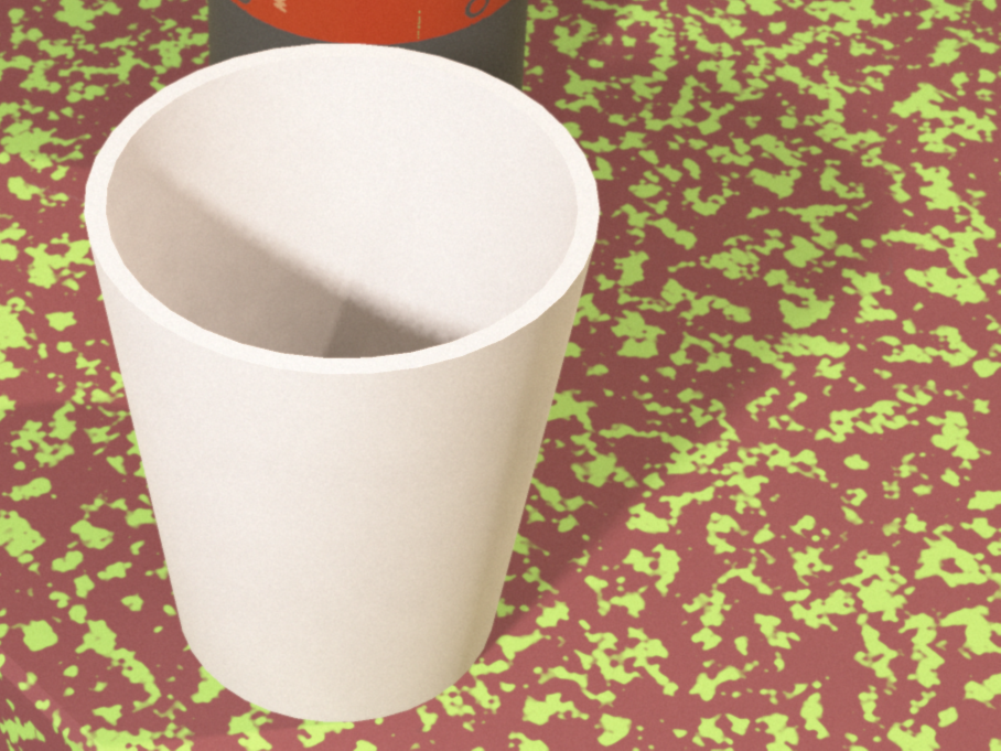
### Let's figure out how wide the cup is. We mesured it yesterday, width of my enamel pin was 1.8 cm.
6.6 cm

